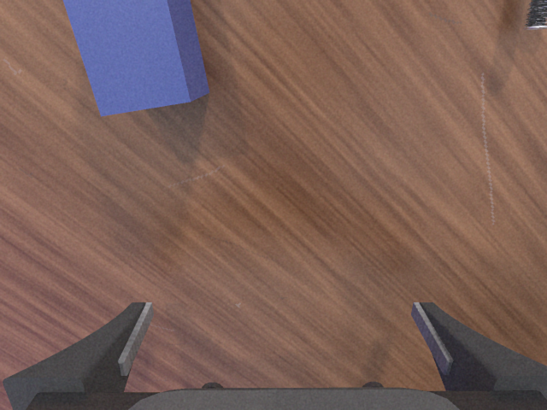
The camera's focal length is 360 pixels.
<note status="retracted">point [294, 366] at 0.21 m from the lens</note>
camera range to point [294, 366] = 0.155 m.
